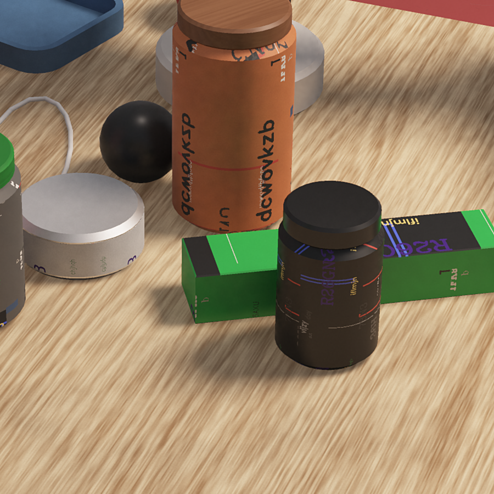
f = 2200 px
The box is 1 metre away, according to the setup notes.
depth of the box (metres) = 1
